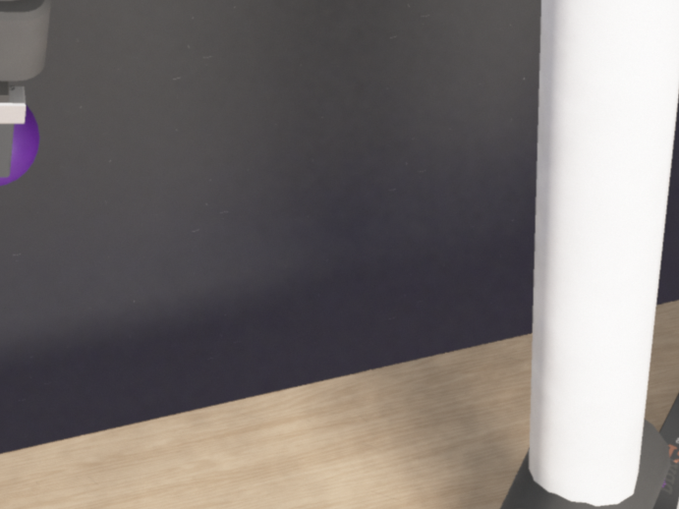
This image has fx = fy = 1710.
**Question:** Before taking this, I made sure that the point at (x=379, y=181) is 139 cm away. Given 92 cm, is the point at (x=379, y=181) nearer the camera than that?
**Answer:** No.

